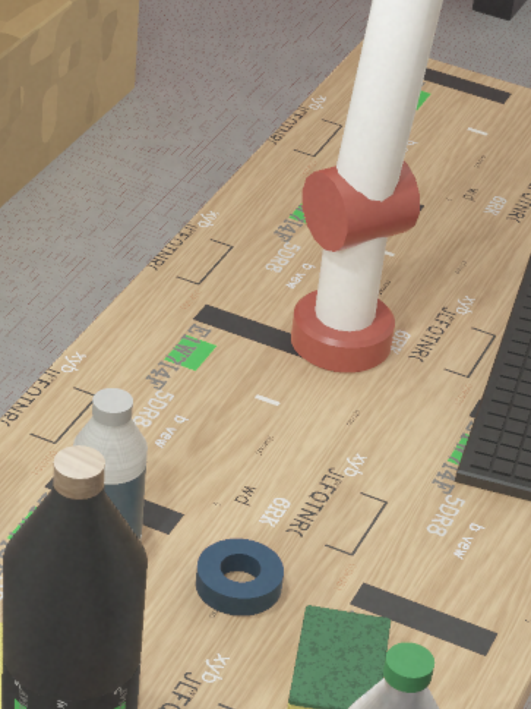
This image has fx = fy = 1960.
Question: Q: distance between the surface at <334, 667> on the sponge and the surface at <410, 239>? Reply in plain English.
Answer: Taking depth into account, the surface at <334, 667> on the sponge and the surface at <410, 239> are 63 centimetres apart.

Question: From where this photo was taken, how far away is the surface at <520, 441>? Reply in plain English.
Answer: The camera is separated from the surface at <520, 441> by 167.5 centimetres.

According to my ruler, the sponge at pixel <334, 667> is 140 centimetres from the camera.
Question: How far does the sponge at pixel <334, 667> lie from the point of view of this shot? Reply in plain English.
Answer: Along the camera's viewing axis, the sponge at pixel <334, 667> is 140 centimetres out.

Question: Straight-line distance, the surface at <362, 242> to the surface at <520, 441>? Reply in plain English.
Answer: The 3D distance between the surface at <362, 242> and the surface at <520, 441> comes to 21.5 centimetres.

